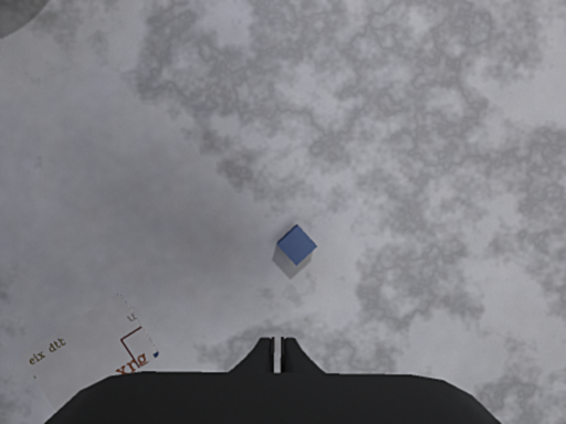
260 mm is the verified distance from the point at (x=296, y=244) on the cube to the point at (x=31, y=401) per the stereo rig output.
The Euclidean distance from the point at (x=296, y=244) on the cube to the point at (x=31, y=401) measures 260 mm.
